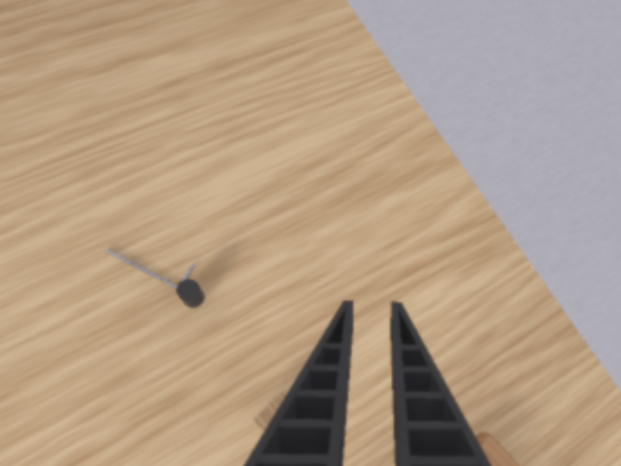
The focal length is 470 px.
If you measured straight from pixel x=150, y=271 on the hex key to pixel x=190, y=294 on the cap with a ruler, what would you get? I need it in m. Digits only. 0.055
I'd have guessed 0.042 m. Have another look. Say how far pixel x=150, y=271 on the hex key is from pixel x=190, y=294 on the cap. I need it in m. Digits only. 0.055
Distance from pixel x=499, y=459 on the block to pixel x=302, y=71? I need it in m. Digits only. 0.45
